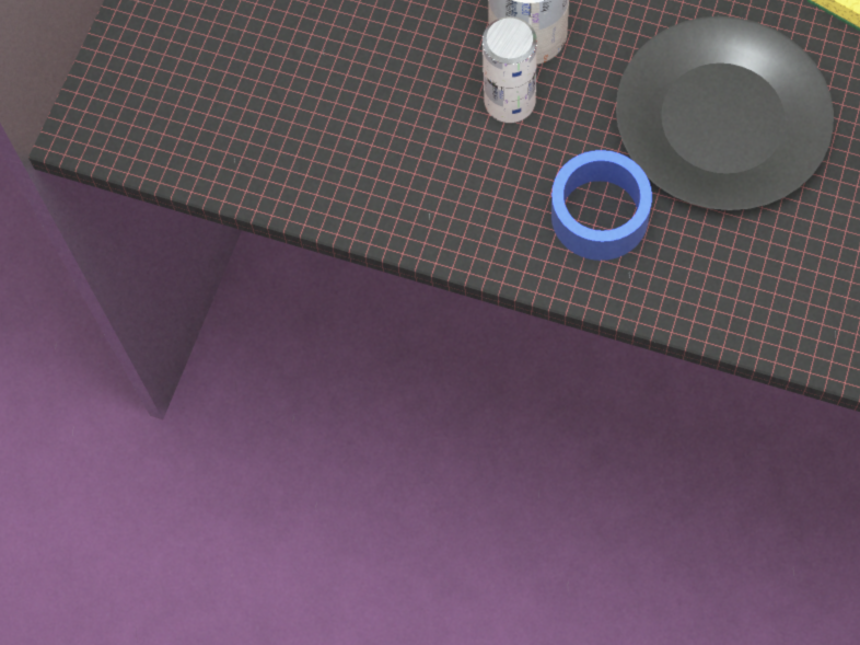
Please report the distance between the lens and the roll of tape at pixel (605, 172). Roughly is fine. around 185 centimeters
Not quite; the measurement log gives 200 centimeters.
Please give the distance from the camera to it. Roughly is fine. 200 centimeters
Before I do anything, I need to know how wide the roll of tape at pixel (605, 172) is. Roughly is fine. around 10 centimeters
